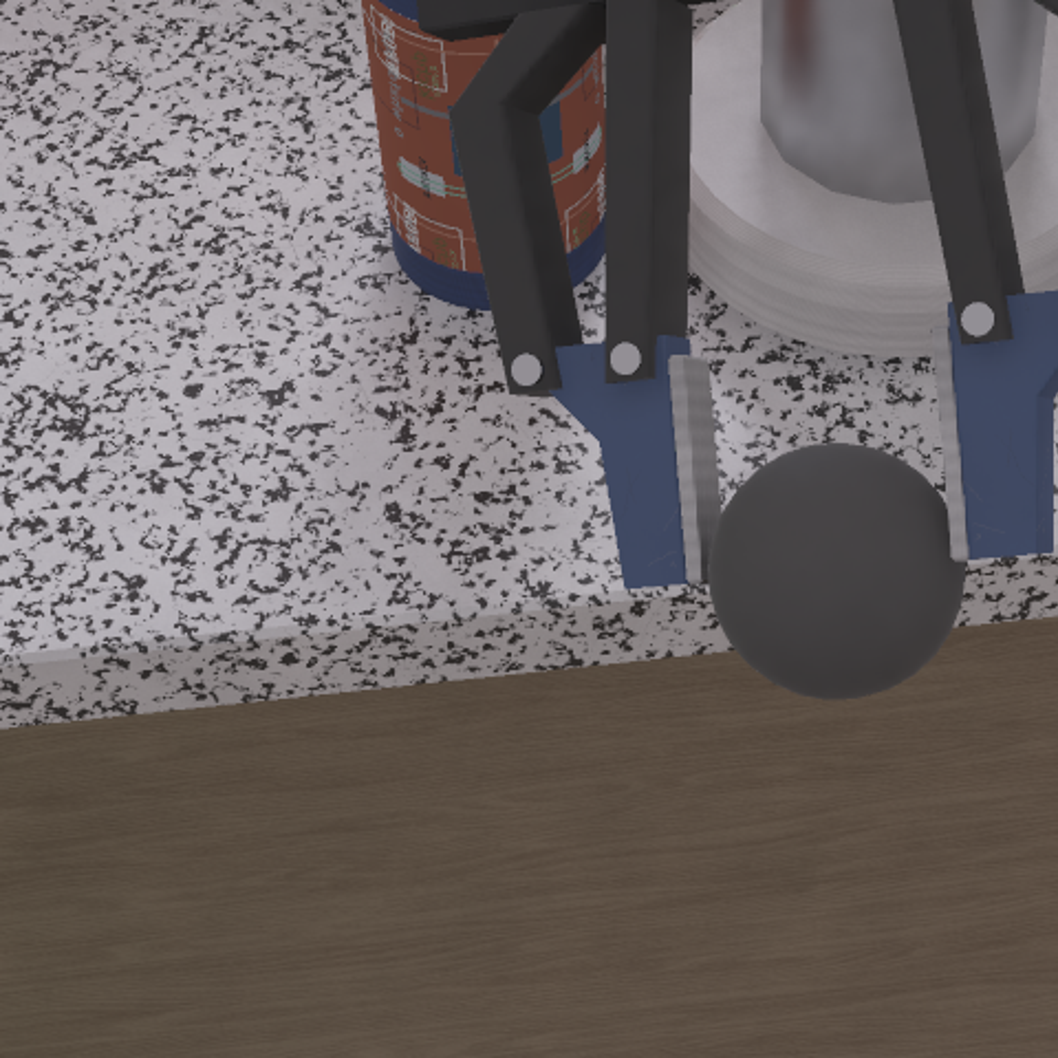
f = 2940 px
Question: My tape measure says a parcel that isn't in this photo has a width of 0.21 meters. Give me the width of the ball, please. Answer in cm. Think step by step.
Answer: Distance from the camera ≈ 40.3 cm
Opposite edges: (714, 610), (949, 534)
Size in pixels = sqrt((949 - 714)^2 + (610 - 534)^2) = 247 px
Physical size = distance from the camera * size in pixels / focal length = 40.3 * 247 / 2940 = 3.4 cm
